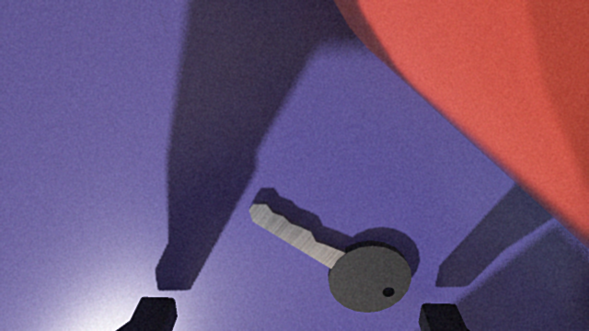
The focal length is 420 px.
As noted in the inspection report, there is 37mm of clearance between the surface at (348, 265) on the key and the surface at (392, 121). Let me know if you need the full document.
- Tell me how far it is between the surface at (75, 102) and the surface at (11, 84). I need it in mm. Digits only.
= 13
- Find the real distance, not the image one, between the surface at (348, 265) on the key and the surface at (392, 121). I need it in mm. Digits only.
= 37
